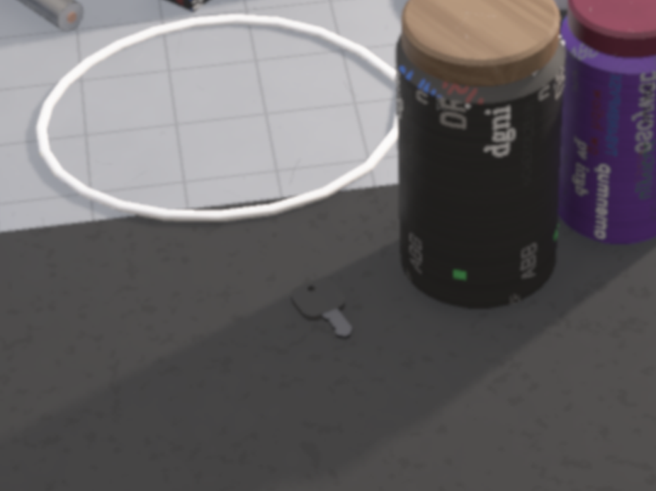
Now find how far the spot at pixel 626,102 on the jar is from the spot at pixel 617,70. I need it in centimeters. 1.8
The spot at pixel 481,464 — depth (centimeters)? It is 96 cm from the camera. 96
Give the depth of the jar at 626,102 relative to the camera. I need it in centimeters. 99.8
